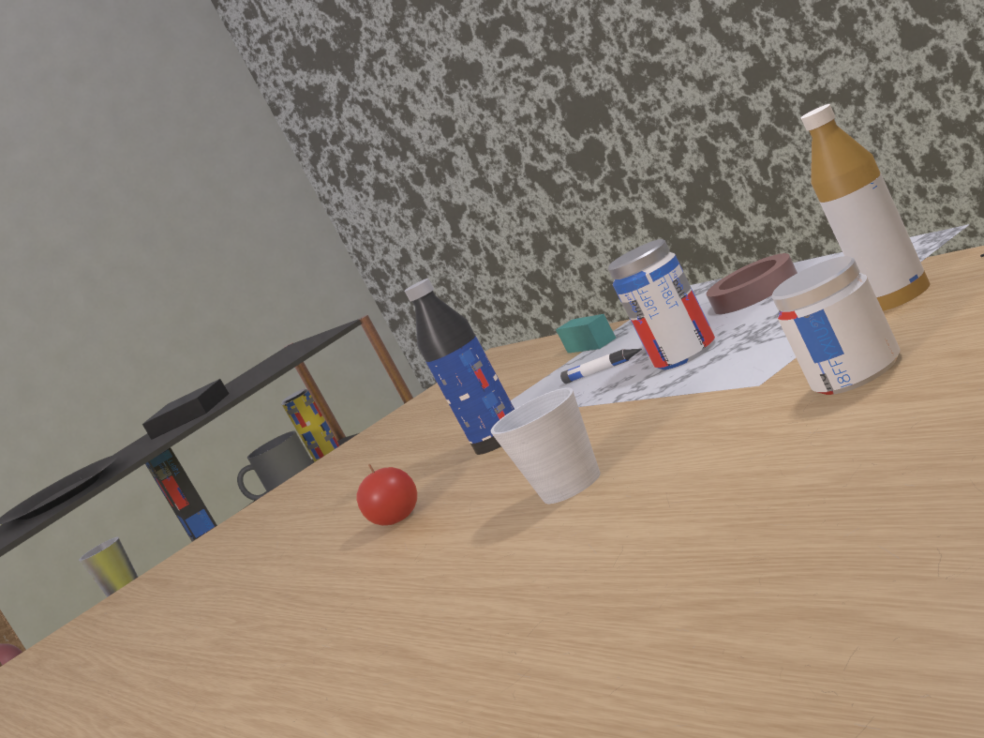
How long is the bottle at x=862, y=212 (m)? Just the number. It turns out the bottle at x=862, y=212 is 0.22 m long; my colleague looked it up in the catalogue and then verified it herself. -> 0.22
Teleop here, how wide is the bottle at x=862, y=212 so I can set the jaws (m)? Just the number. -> 0.07
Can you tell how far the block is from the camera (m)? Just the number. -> 2.01
